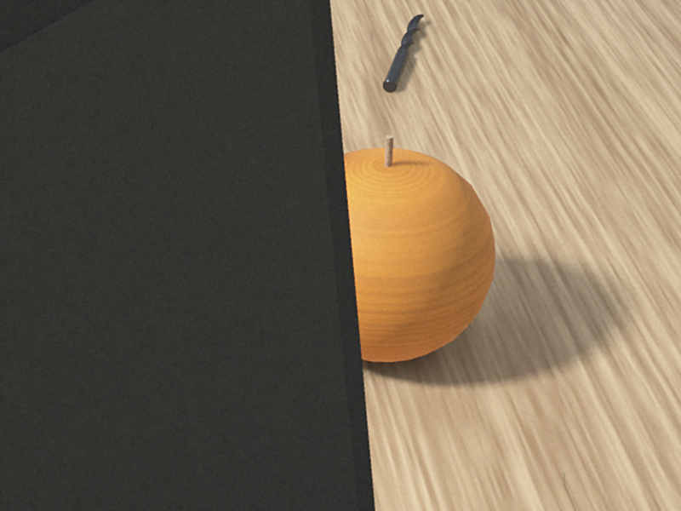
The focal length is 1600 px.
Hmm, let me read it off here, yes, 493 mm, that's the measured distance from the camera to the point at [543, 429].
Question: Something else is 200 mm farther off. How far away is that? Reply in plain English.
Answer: That would be 693 mm.

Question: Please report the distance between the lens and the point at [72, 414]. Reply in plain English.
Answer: The distance between the lens and the point at [72, 414] is 278 mm.

